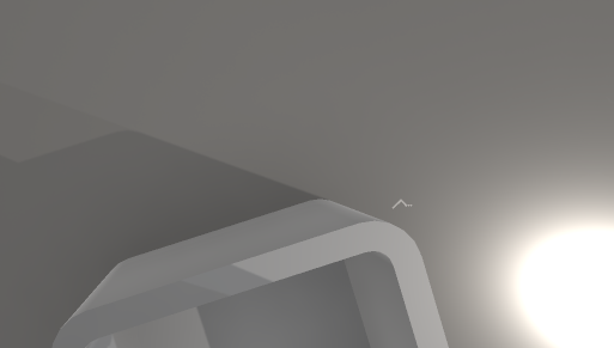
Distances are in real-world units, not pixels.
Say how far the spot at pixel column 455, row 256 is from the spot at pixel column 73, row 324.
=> 13.8 cm
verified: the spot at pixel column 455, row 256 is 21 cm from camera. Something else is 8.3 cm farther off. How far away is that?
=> 29.3 cm
